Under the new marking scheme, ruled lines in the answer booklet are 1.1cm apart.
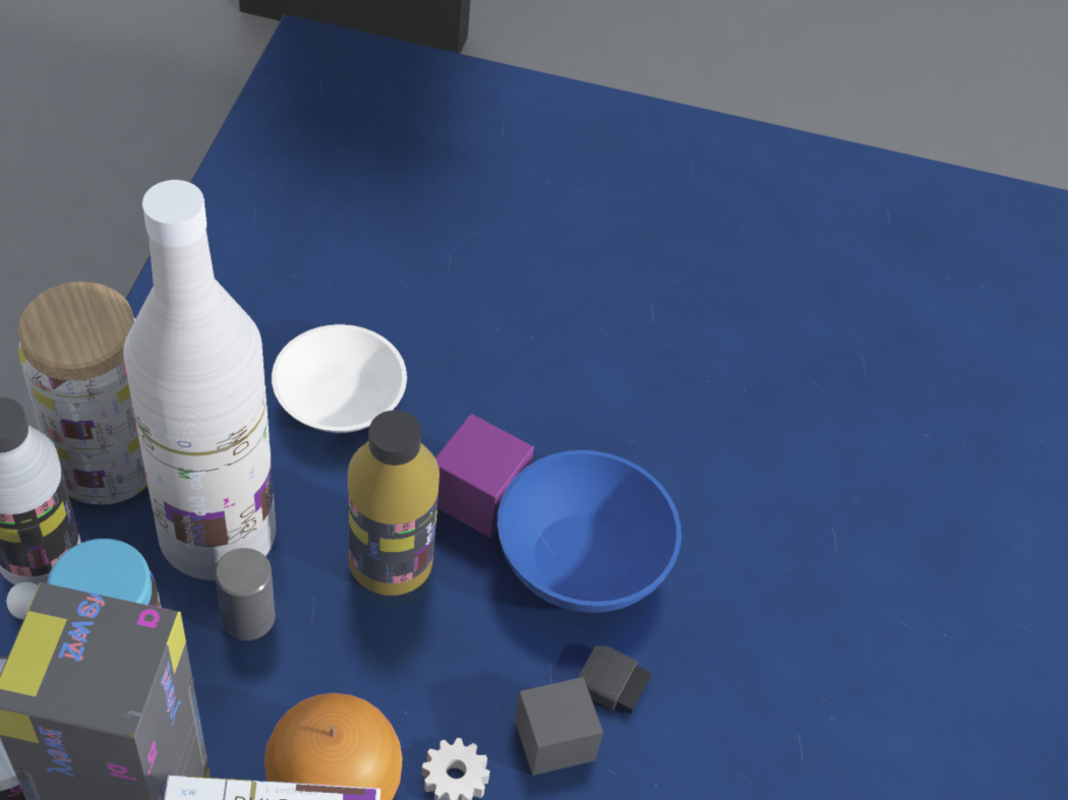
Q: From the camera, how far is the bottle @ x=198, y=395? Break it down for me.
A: Actual size: about 7.3 cm
Edge pixels: (131, 391), (263, 367)
Apparent size = sqrt((263 - 131)^2 + (391 - 367)^2) = 134 px
Focal length: about 1560 px
Distance = focal length * actual size / apparent size = 1560 * 7.3 / 134 = 85.0 cm
